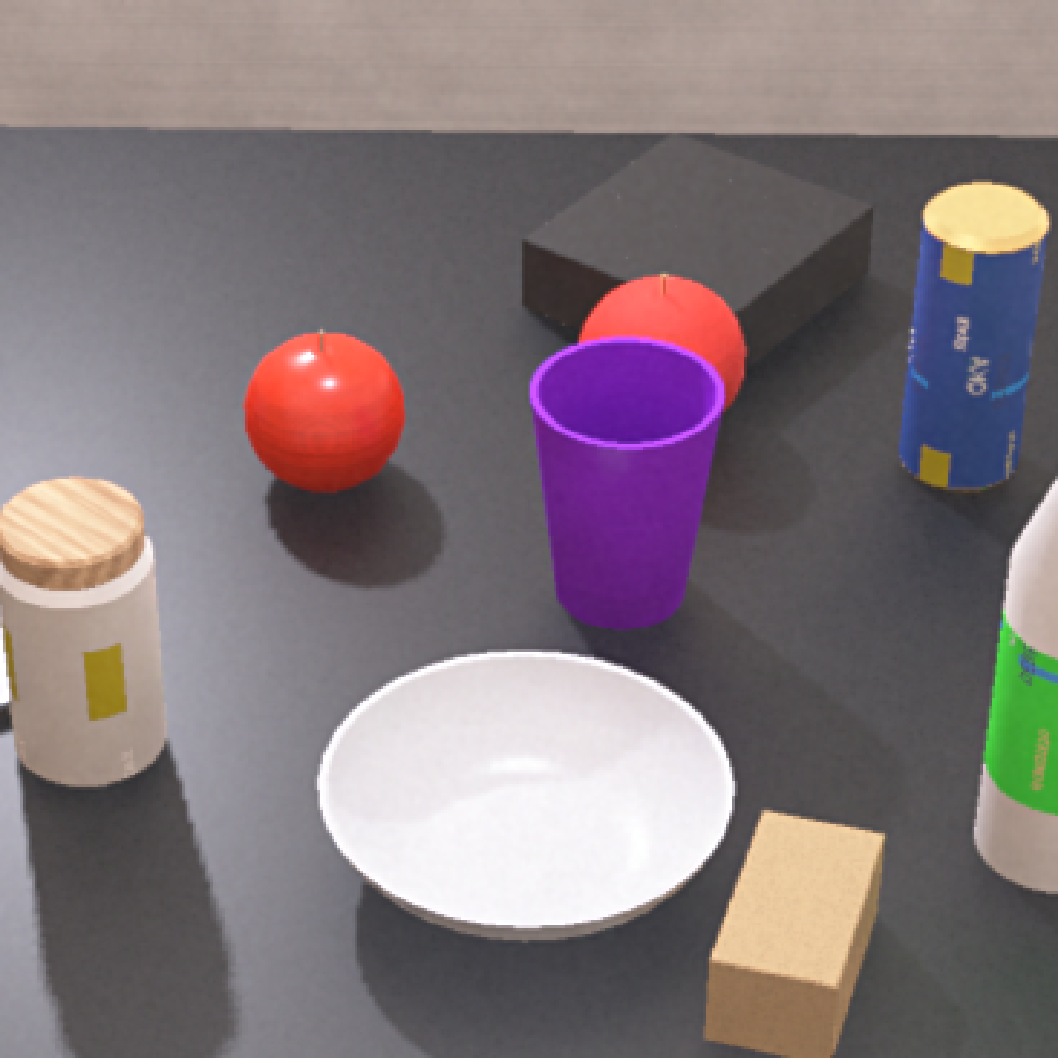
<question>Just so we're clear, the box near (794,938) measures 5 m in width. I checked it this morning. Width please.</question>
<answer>5 m can't be right. It looks like about 5 cm.</answer>
